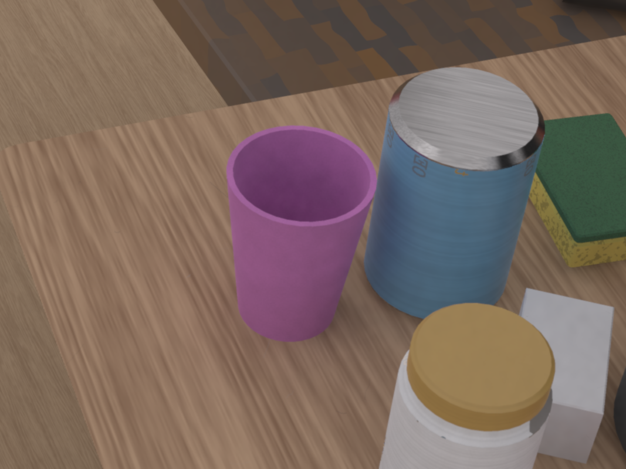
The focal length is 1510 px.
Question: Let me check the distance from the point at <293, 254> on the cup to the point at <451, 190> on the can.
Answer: 78 millimeters.

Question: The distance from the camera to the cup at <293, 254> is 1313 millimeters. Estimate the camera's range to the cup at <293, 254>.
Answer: 1313 millimeters.

